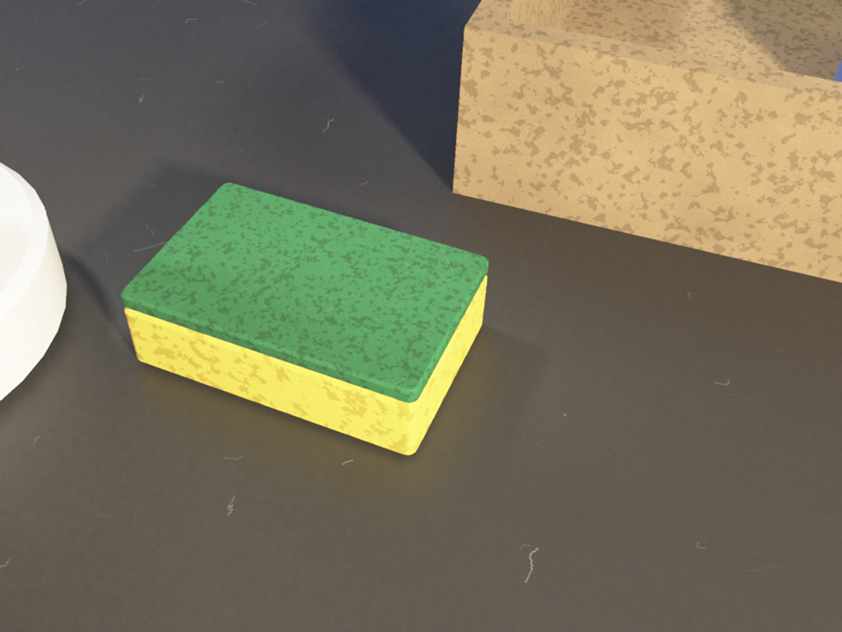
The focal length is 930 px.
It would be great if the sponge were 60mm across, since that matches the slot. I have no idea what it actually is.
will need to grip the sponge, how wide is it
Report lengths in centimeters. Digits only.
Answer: 7.2
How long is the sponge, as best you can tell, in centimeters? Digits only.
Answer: 10.8
